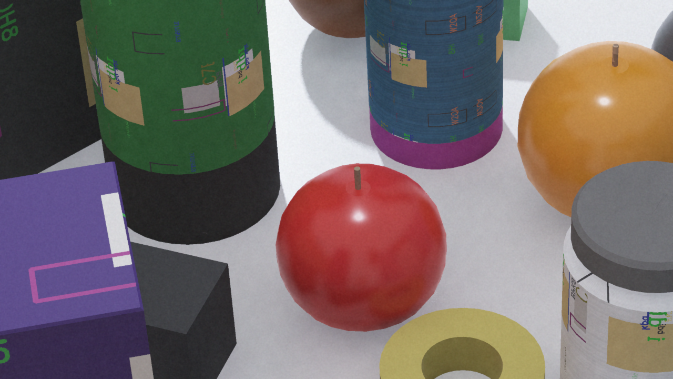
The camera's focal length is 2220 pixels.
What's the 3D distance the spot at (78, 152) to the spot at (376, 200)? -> 19 cm.
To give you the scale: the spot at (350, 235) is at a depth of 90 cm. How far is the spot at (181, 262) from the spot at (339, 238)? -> 7 cm.
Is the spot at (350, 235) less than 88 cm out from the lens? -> No.
